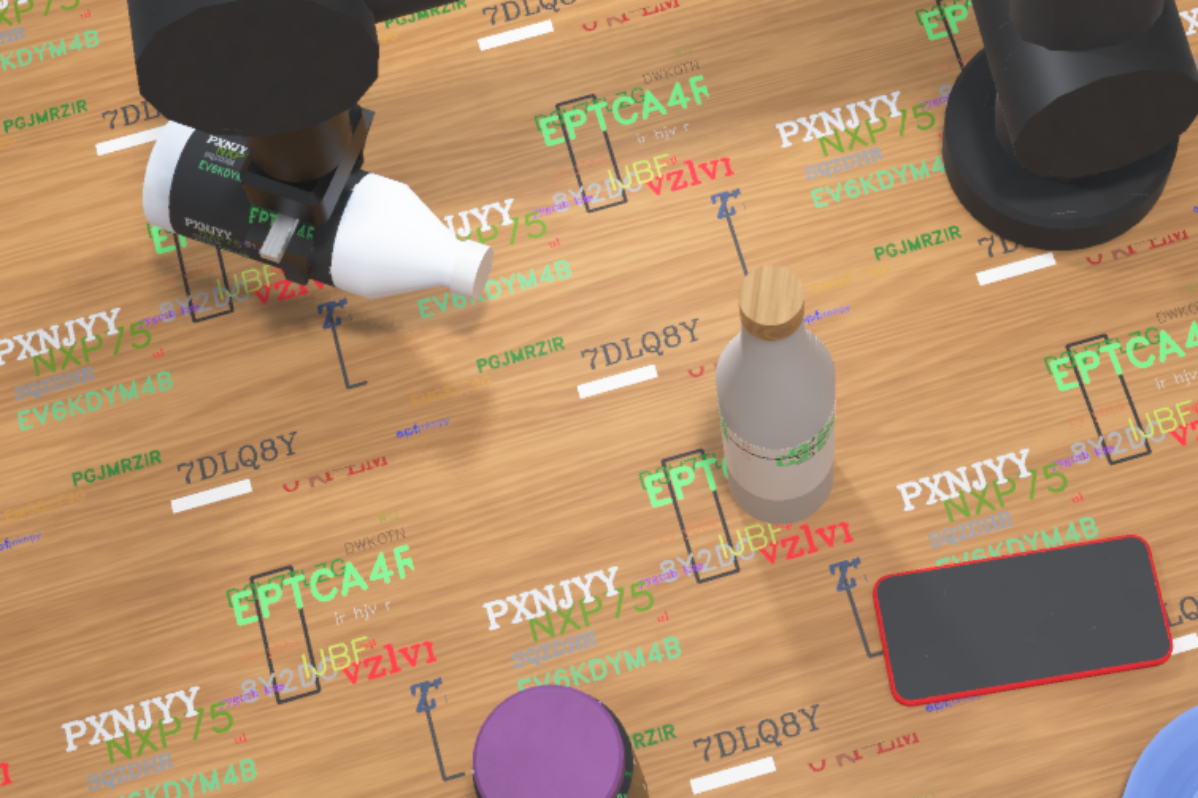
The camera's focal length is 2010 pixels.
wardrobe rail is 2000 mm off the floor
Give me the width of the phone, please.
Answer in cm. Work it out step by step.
Distance from the camera ≈ 108.9 cm
Opposite edges: (1011, 554), (1033, 685)
Span in pixels = √((1033 - 1011)² + (685 - 554)²) = 133 px
Real span = distance from the camera × span in pixels / focal length = 108.9 × 133 / 2010 = 7.2 cm
